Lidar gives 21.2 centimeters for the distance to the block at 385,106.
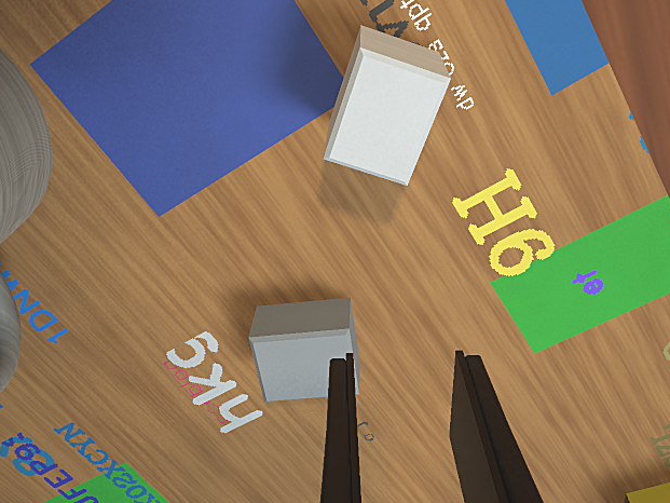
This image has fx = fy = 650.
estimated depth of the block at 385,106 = 21.2 centimeters.
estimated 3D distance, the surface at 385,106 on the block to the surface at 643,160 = 11.9 centimeters.
